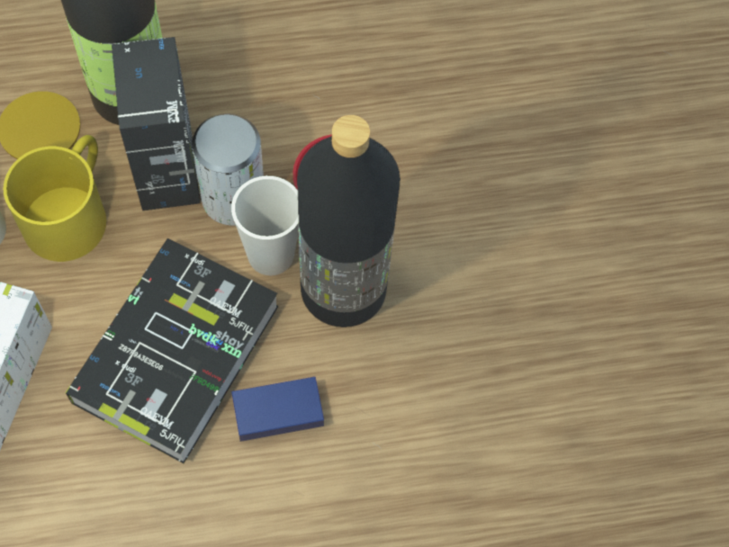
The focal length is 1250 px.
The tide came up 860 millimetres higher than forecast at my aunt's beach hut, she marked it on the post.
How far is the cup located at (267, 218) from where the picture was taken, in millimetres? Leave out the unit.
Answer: 1266
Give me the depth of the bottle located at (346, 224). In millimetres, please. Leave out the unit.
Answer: 1048
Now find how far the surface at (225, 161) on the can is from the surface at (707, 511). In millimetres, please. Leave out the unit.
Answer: 566
